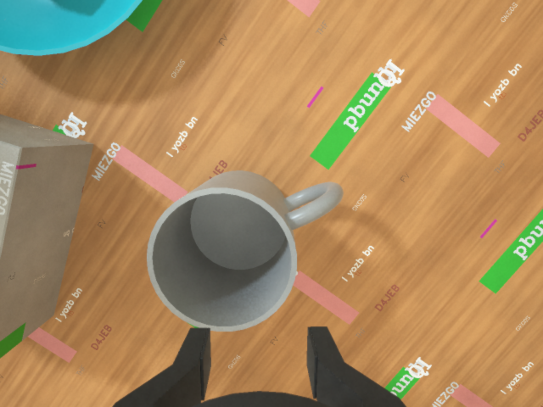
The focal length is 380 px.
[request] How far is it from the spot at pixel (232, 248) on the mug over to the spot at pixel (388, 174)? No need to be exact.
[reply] Approximately 13 cm.
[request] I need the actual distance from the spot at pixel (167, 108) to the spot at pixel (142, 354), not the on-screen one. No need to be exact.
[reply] Approximately 20 cm.
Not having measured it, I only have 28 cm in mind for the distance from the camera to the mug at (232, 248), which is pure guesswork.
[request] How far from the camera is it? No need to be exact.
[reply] Approximately 29 cm.
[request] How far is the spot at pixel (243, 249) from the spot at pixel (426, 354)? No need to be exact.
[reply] Approximately 17 cm.
